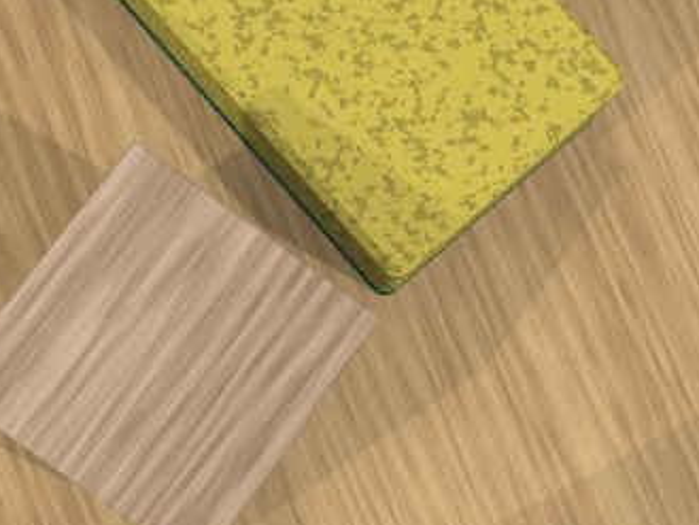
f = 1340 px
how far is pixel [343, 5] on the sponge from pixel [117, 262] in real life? 70 millimeters
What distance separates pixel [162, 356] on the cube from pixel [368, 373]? 65 millimeters
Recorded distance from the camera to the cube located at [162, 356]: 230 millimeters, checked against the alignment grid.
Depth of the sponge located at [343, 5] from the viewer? 265 millimeters
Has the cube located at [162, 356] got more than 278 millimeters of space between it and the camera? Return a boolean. false
